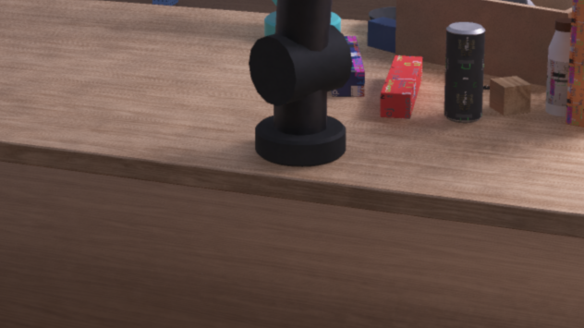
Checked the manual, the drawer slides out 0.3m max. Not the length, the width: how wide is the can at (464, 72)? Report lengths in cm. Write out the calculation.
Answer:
Depth ≈ 167.4 cm
Opposite edges: (446, 72), (483, 73)
Size in pixels = √((483 − 446)² + (73 − 72)²) = 37 px
Focal length ≈ 1210 px
True size = depth × size in pixels / focal length = 167.4 × 37 / 1210 = 5.1 cm
